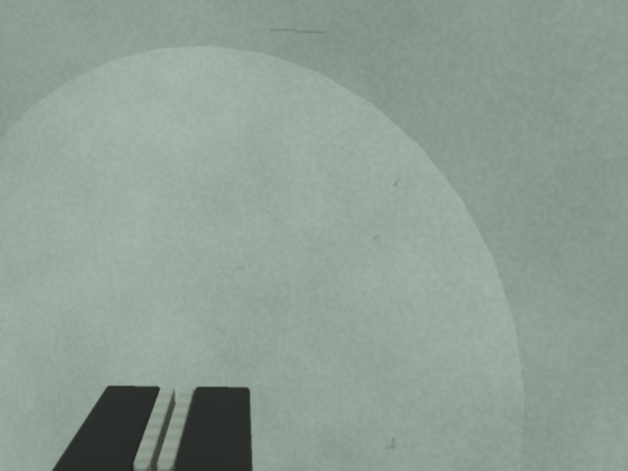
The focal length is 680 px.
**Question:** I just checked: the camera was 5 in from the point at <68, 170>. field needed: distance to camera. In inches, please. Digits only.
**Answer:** 5

